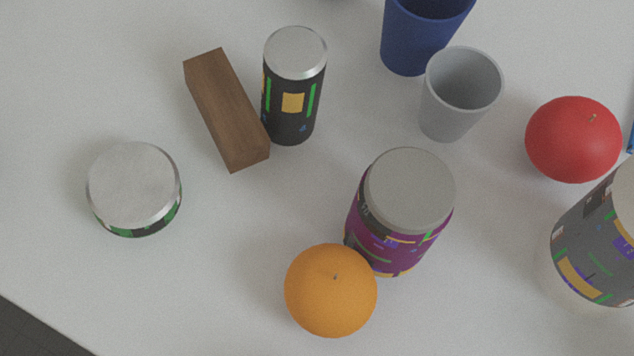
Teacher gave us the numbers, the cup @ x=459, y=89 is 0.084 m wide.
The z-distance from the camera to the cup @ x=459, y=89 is 0.65 m.
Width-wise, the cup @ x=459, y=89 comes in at 0.084 m.
